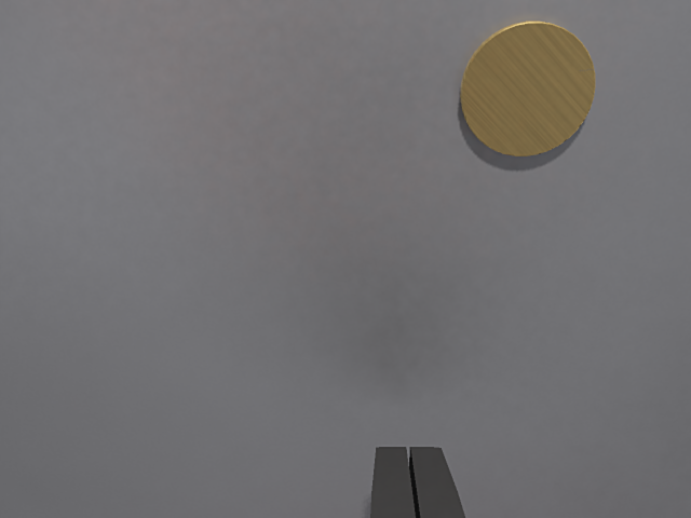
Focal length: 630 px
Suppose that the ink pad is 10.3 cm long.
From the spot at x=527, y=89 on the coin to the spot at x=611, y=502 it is 9.9 cm.
